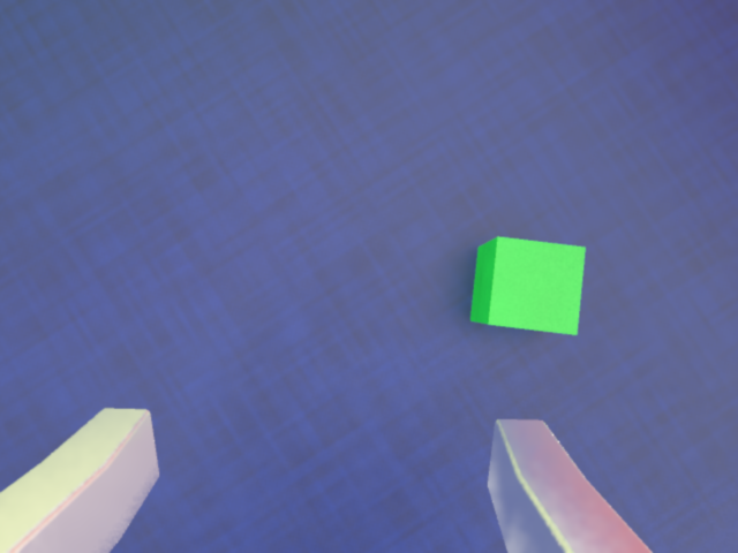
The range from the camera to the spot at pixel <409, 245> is 25.8 cm.
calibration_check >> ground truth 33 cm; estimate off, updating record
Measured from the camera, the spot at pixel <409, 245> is 33 cm away.
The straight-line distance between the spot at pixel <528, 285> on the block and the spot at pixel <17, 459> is 35.1 cm.
